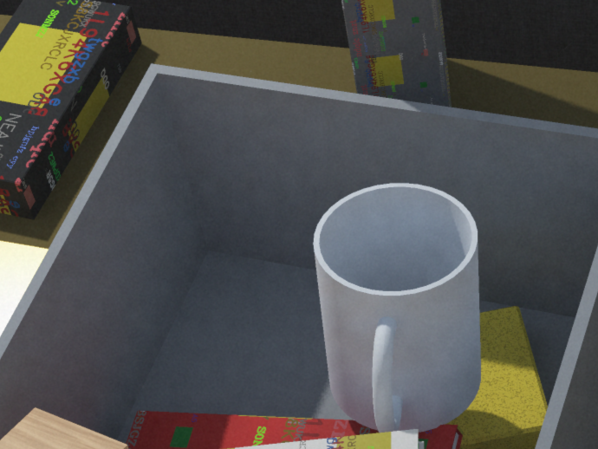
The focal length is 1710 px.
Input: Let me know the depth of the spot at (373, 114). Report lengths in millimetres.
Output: 993
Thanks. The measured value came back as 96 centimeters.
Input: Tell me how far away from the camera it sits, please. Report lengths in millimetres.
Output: 960
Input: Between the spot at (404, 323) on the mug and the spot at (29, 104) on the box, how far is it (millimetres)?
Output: 432
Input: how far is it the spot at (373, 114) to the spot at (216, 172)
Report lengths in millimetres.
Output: 133
